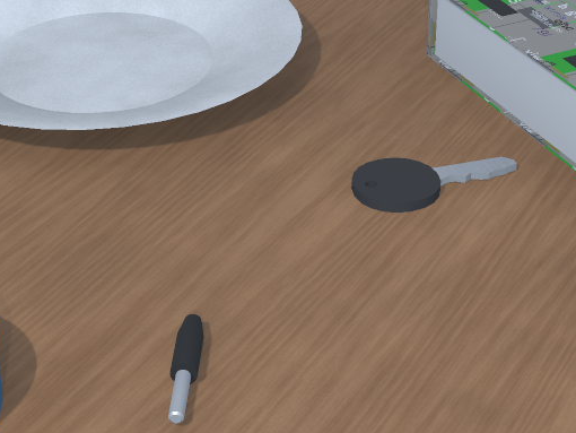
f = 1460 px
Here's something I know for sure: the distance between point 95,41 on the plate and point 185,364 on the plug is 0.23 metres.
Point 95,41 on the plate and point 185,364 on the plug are 0.23 metres apart.
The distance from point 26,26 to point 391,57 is 0.16 metres.
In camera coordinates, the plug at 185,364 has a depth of 0.42 metres.
